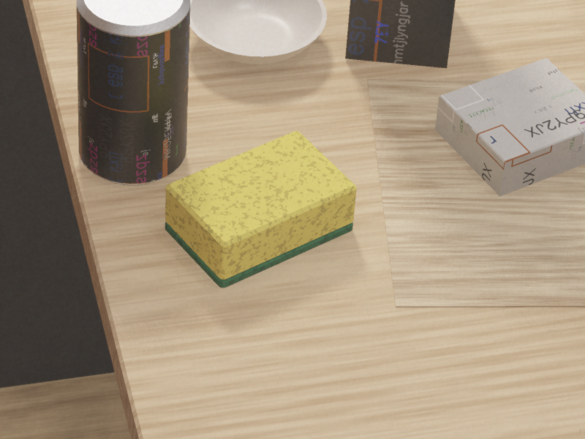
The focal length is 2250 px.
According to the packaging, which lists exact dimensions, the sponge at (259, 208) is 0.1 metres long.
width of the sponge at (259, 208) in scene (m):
0.07
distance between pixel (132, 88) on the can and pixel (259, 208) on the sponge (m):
0.1
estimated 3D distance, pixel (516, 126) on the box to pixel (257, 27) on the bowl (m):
0.19
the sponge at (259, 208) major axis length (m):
0.1
